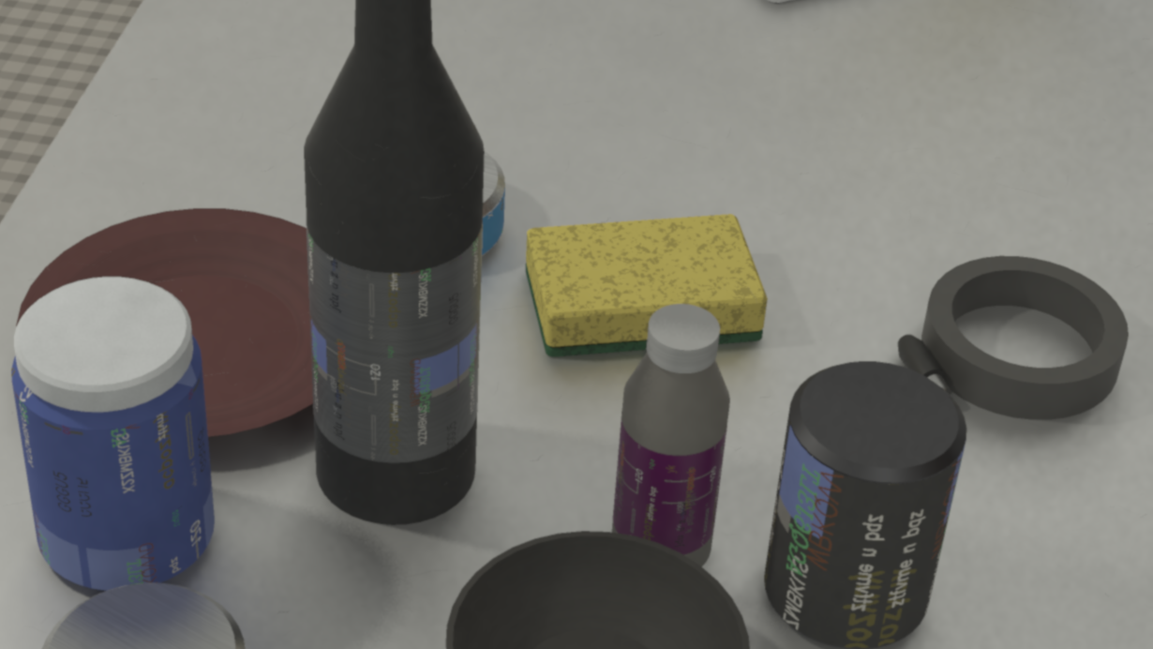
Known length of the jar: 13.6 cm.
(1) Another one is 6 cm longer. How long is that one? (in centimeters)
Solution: Going by the figure you gave, it's 19.6 cm.
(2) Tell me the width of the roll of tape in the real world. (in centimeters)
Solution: 9.8 cm
